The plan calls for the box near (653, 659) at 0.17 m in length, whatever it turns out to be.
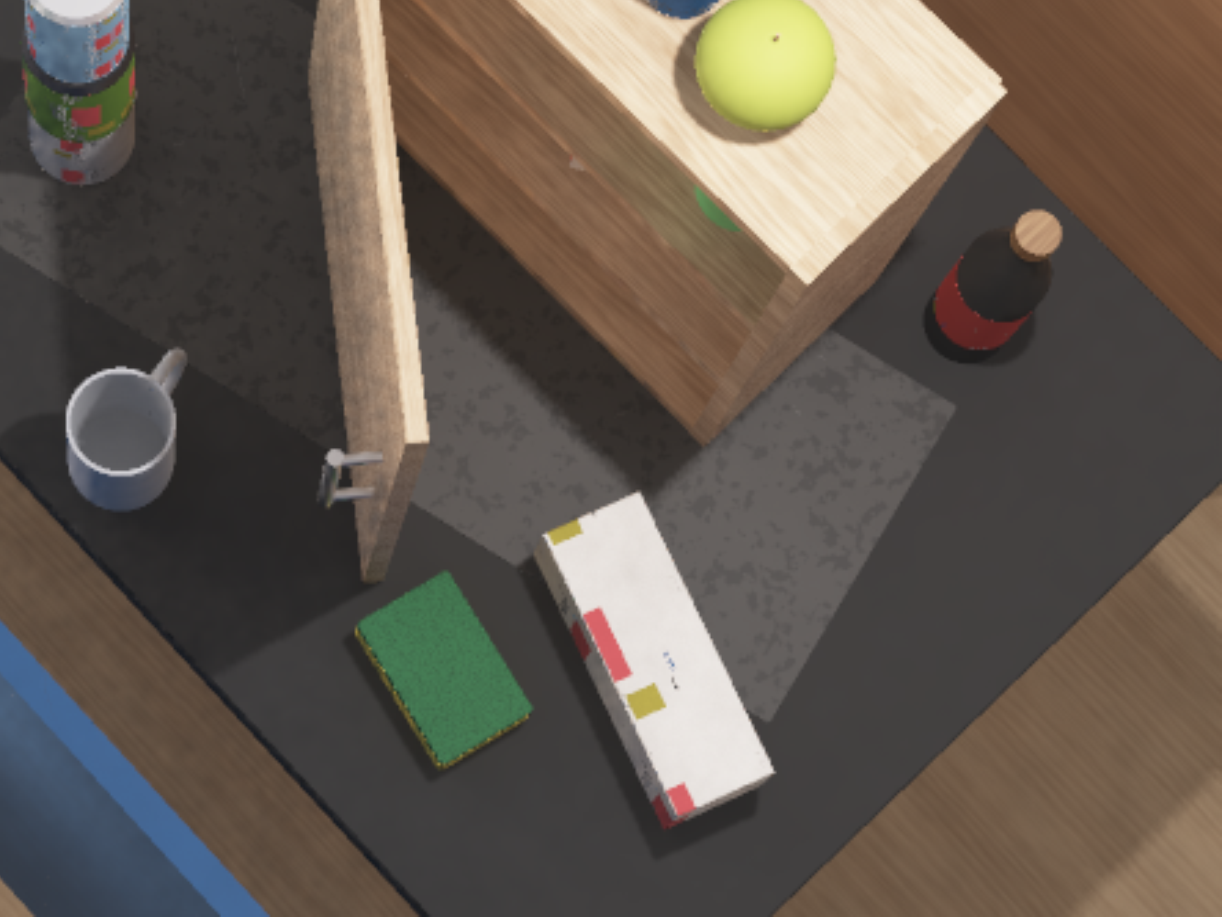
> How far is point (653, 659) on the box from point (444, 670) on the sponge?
Around 0.14 m
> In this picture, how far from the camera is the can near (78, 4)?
Around 2.44 m
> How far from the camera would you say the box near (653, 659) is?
Around 2.63 m
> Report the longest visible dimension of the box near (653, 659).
Around 0.21 m
